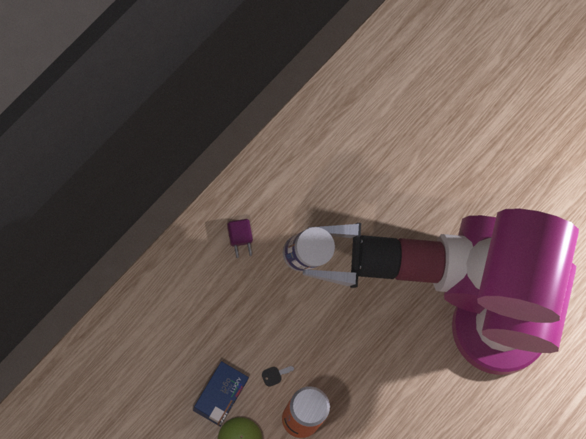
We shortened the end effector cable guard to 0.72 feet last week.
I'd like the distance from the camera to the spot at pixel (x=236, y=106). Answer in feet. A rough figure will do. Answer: 11
